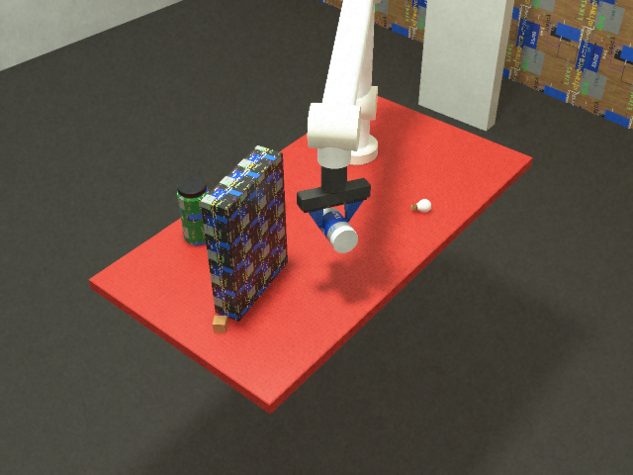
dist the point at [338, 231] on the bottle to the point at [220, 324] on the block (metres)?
0.3

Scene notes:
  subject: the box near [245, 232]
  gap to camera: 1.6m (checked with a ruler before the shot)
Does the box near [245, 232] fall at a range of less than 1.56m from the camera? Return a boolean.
False

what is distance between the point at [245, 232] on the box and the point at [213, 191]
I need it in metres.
0.11

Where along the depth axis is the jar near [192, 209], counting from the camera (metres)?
1.81

